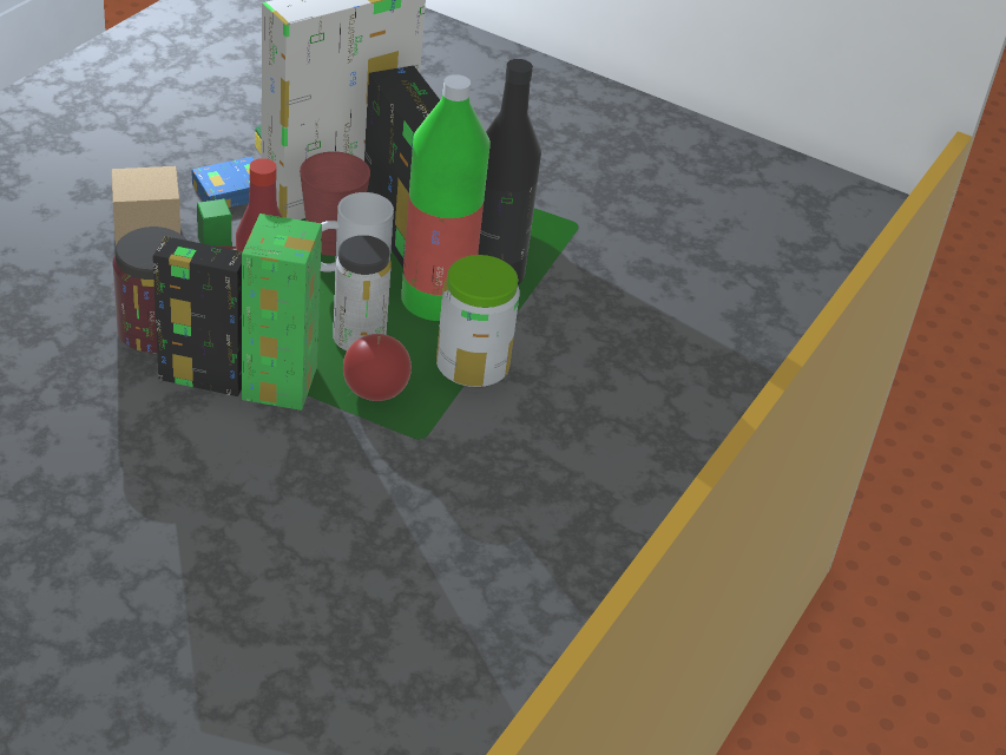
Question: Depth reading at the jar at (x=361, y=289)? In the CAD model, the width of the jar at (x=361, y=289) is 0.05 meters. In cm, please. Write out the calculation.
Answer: Real span = 5.0 cm, as given
Opposite edges: (335, 291), (388, 294)
Span in the image = √((388 − 335)² + (294 − 291)²) = 53 px
Focal length ≈ 1600 px
Distance from the camera = focal length × real span / span in the image = 1600 × 5.0 / 53 = 150.9 cm
